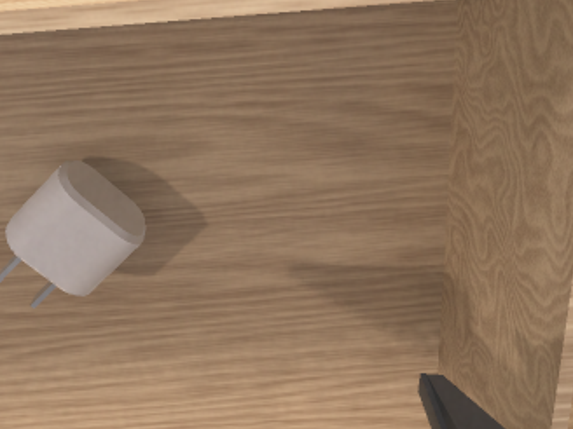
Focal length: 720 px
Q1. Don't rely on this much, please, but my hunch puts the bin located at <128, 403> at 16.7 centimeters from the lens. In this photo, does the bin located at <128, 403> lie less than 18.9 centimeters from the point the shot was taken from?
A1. No.

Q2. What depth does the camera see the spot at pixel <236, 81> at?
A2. That's 20.2 centimeters.

